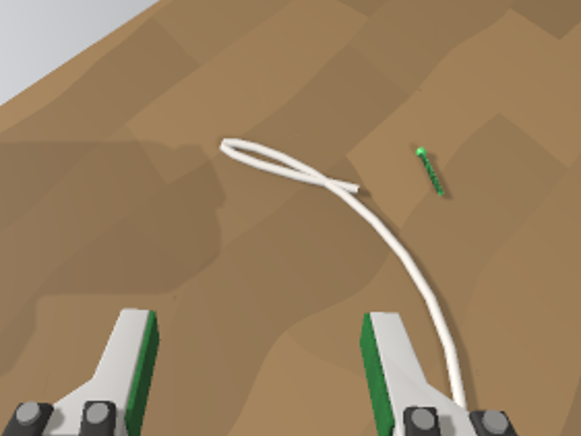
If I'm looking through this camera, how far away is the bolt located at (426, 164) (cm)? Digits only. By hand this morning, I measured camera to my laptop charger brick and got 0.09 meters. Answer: 25.9
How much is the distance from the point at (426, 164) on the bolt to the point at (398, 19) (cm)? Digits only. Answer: 9.9
